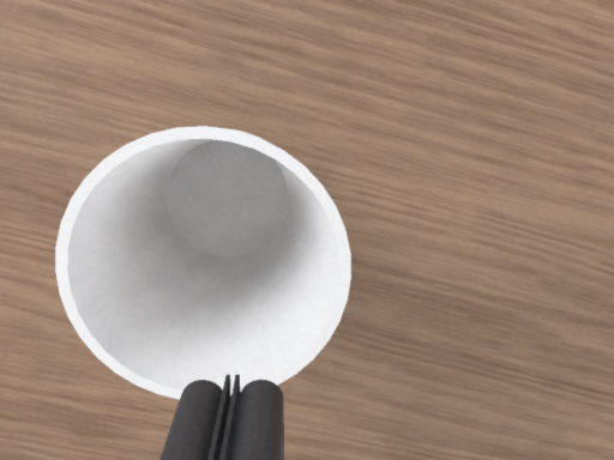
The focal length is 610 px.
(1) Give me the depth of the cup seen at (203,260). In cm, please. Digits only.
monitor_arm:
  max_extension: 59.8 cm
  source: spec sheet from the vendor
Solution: 24.1
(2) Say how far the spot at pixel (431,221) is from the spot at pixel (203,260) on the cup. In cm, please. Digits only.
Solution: 9.5
